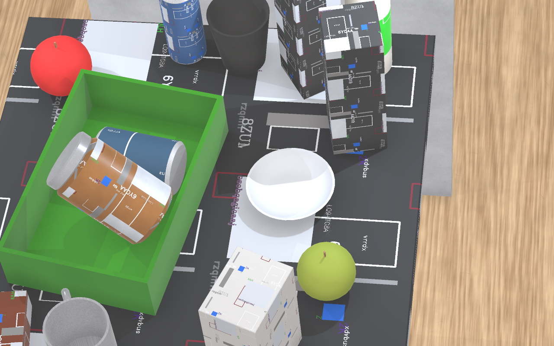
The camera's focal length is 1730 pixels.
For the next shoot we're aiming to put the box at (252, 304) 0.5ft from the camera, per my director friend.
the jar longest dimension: 0.5ft
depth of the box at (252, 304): 6.4ft
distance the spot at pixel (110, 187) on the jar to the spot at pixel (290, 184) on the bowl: 0.9ft
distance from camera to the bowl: 7.4ft
